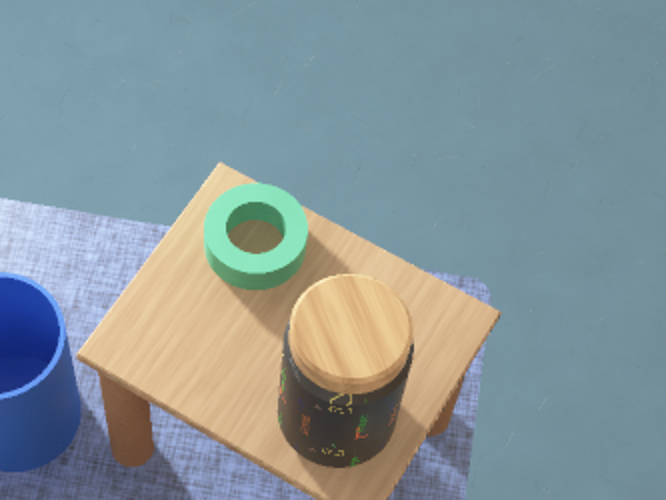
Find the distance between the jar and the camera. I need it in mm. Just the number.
673

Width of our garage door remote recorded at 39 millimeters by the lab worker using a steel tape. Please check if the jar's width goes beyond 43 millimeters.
yes

